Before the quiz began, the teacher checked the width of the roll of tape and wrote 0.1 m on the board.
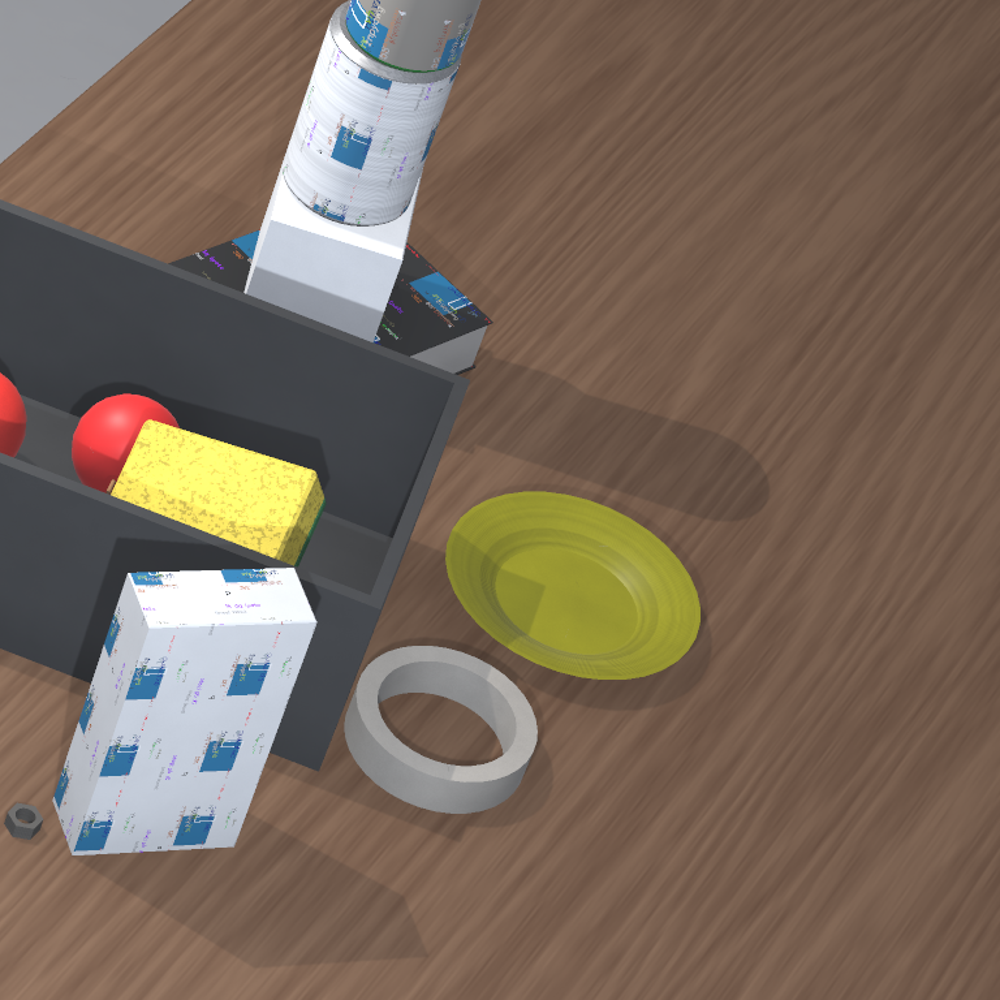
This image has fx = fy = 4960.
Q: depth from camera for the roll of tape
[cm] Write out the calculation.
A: Actual size ≈ 10.0 cm (given)
Opposite edges: (353, 694), (526, 763)
Size in pixels = √((526 − 353)² + (763 − 694)²) = 186 px
Depth = focal length × actual size ÷ size in pixels = 4960 × 10.0 ÷ 186 = 266.7 cm
